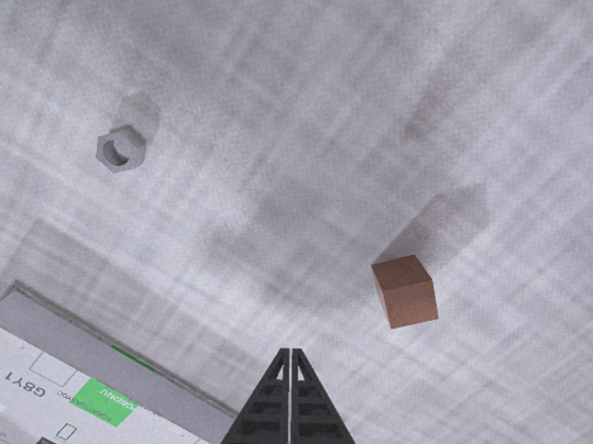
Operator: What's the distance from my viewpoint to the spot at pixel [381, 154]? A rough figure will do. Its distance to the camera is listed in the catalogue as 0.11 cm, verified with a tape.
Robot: Roughly 0.11 metres. The 0.11 cm figure must have the wrong number or unit.
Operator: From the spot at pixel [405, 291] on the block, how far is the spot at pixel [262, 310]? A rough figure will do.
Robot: 0.06 metres
